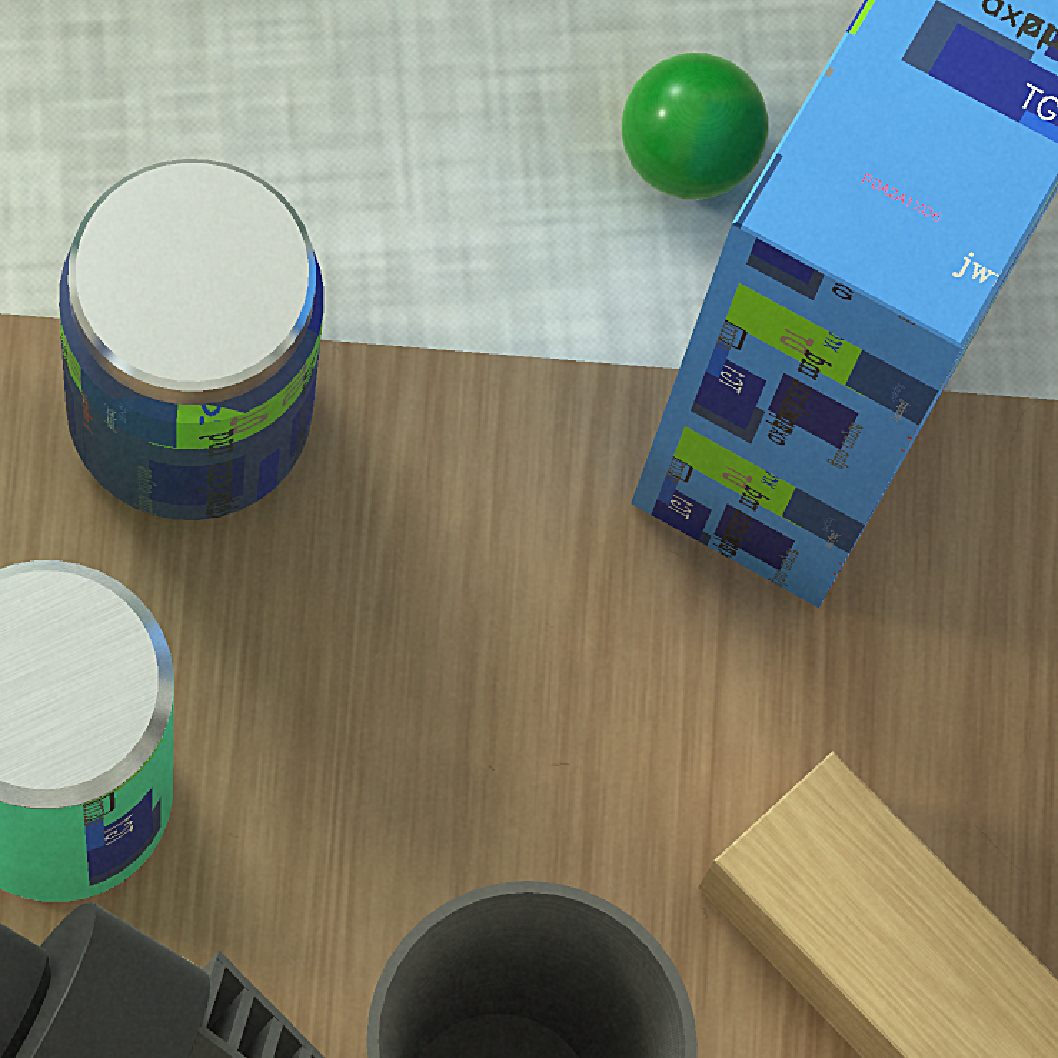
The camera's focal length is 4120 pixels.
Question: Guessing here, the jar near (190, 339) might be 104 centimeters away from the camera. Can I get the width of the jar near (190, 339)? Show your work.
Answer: Depth: about 110.9 cm
Opposite edges: (62, 339), (319, 339)
Size in pixels = 319 - 62 = 257 px
Physical size = depth * size in pixels / focal length = 110.9 * 257 / 4120 = 6.9 cm
